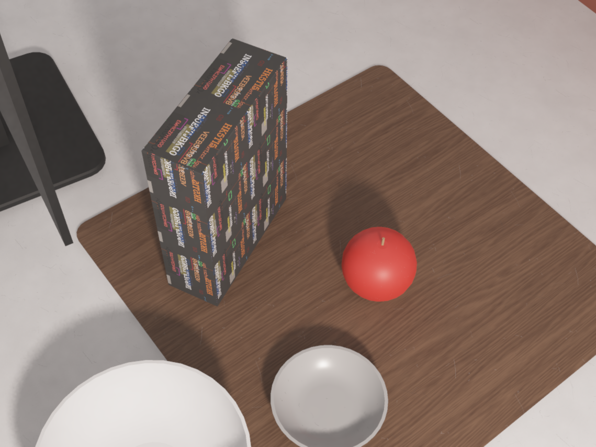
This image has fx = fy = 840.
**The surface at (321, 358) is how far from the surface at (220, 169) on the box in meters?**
0.214 meters

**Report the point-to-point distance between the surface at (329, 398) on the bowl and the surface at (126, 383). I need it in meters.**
0.188 meters

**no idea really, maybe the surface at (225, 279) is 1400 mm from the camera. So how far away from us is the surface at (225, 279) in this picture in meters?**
0.837 meters

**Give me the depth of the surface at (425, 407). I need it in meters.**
0.786 meters

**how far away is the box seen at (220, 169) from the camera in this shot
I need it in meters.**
0.71 meters

